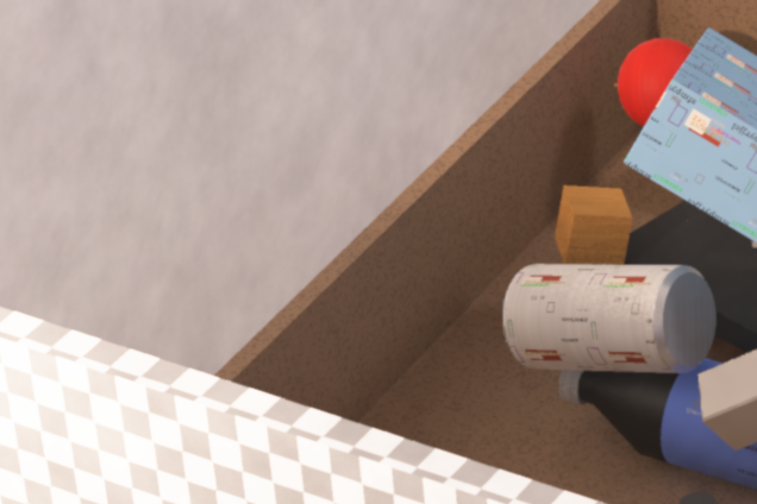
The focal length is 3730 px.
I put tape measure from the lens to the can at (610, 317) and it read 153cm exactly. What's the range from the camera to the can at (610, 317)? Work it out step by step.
Distance from the camera = 153.0 cm (your figure)
So the depth is 153.0 cm.
